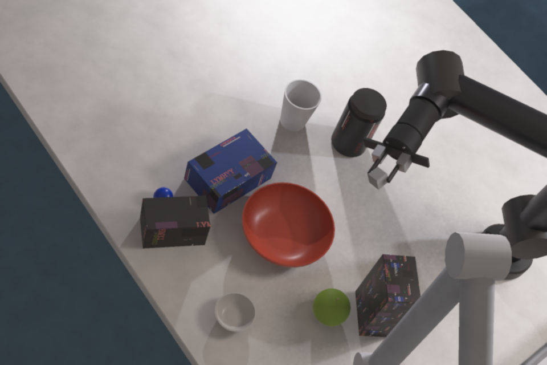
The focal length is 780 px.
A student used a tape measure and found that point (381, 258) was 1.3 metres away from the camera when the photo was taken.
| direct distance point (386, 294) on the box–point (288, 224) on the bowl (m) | 0.27 |
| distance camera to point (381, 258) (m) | 1.3 |
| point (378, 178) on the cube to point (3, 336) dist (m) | 1.27 |
